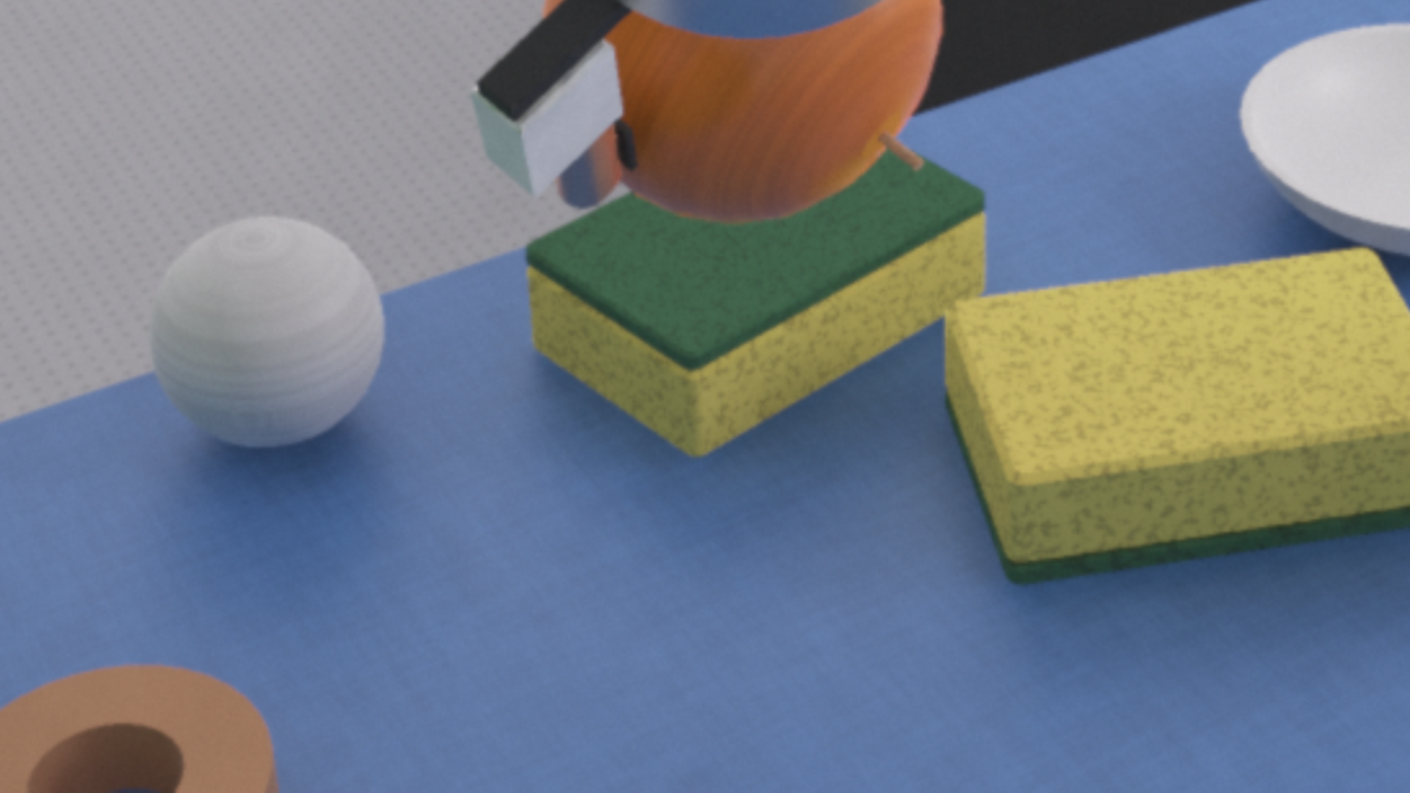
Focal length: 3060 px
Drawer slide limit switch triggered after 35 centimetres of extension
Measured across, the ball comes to 5 centimetres.
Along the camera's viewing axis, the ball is 73 centimetres out.
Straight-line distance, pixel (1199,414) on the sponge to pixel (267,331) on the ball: 22 centimetres.
